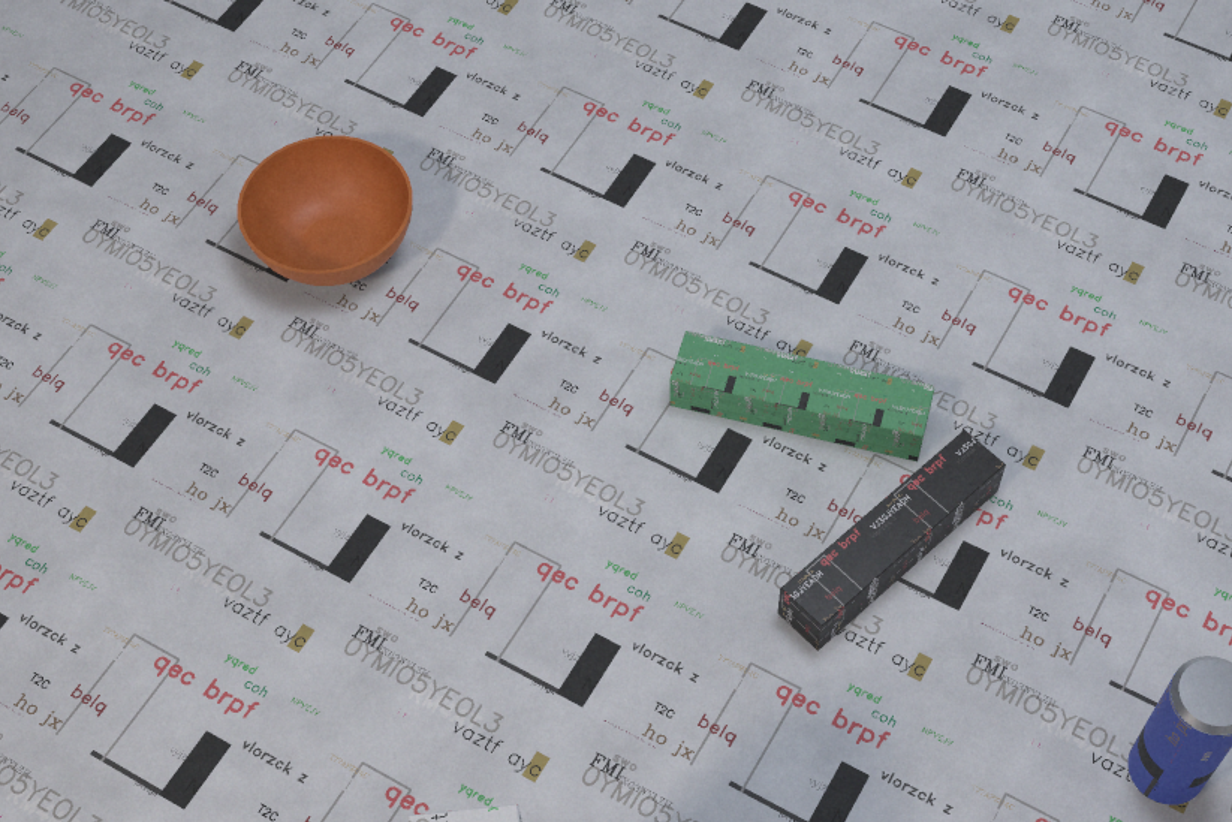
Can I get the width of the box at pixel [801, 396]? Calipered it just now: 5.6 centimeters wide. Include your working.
Actual size = 5.6 cm, as given
No estimate is needed, so the answer is 5.6 cm.
